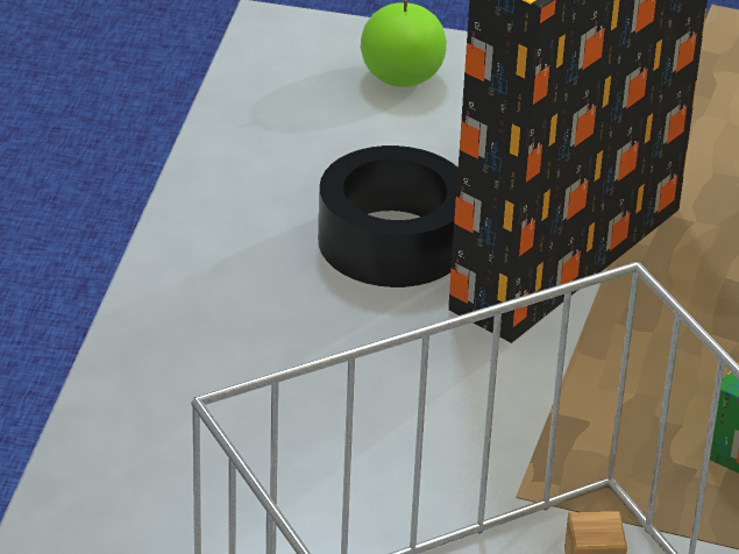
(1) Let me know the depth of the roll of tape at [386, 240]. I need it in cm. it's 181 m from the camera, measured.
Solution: 181 m can't be right. It looks like about 181 centimetres.
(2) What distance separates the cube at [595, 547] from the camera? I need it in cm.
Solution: ~159 centimetres
